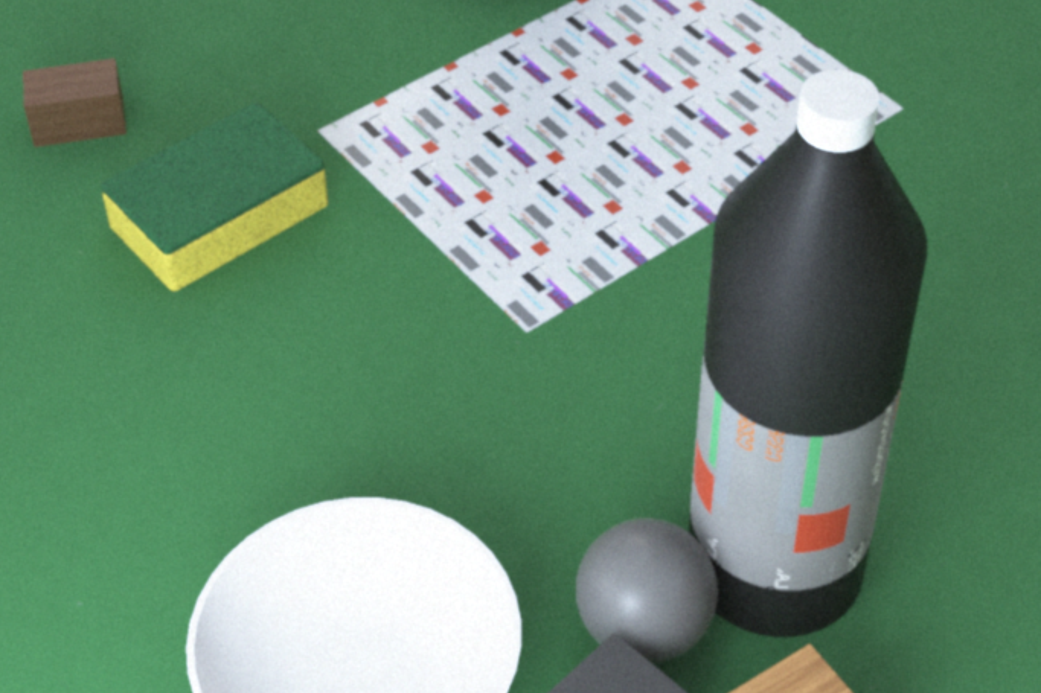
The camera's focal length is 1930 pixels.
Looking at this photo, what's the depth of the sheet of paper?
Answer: about 1188 mm
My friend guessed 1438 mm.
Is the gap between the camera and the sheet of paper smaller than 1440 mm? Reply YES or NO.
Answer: YES
